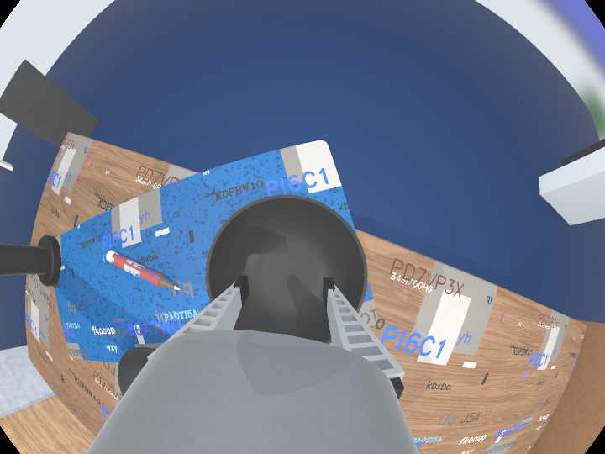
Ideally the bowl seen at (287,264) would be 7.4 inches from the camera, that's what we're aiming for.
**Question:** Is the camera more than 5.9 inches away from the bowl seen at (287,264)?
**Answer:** yes

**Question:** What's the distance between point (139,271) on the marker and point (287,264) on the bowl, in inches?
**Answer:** 6.7

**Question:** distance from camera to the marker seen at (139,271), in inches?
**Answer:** 8.1

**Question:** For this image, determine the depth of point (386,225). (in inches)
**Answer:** 33.1

